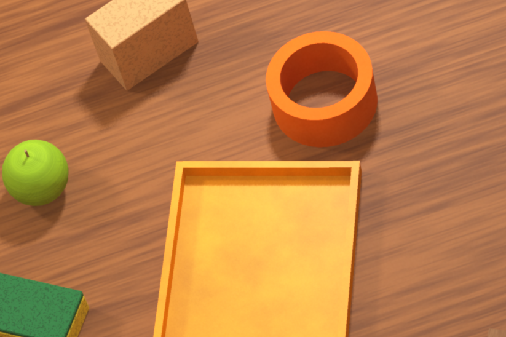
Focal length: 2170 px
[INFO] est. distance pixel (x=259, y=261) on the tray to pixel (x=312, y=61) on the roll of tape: 22 cm
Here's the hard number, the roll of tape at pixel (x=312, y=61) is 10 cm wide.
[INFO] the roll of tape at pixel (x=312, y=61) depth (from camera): 210 cm
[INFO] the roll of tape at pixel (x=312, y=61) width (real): 10 cm
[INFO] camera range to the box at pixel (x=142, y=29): 209 cm
